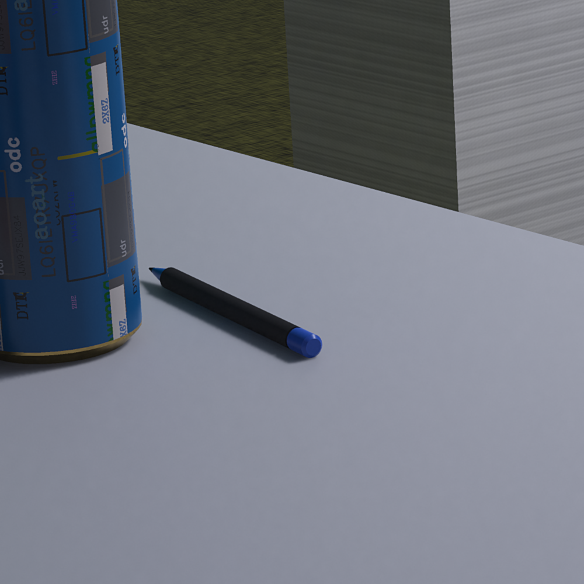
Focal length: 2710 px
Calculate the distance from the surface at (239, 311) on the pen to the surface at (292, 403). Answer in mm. 72 millimetres
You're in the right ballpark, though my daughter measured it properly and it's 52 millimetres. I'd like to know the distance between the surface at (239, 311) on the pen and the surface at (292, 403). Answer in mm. 52 millimetres
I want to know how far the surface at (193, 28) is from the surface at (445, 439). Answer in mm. 2965 millimetres
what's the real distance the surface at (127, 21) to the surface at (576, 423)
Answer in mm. 3034 millimetres
